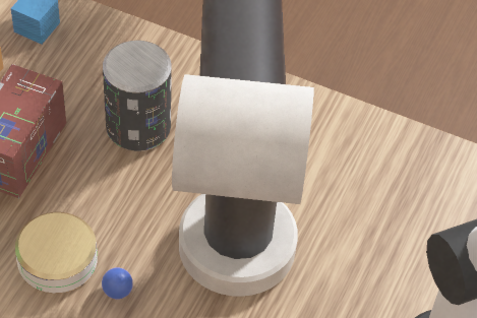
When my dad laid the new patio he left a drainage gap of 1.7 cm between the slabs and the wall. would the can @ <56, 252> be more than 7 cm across yes
